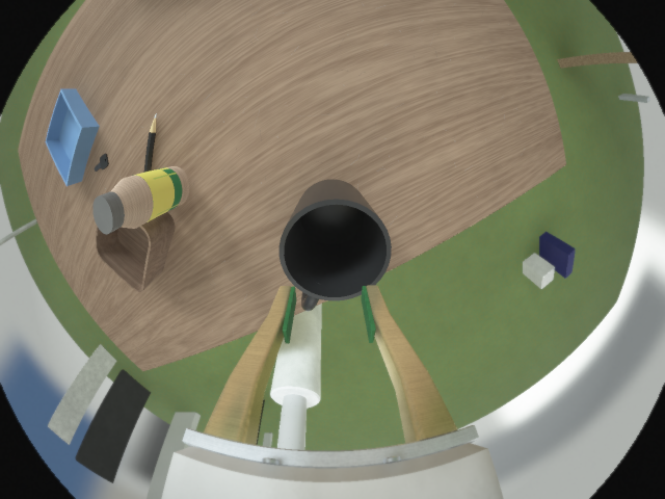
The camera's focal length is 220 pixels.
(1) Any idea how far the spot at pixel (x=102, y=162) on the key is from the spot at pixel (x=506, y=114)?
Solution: 505 mm
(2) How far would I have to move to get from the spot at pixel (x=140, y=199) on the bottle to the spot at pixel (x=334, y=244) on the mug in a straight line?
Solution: 183 mm
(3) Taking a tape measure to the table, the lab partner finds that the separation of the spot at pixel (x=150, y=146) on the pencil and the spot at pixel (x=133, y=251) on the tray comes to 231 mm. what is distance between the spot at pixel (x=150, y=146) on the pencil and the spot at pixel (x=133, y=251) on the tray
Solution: 231 mm
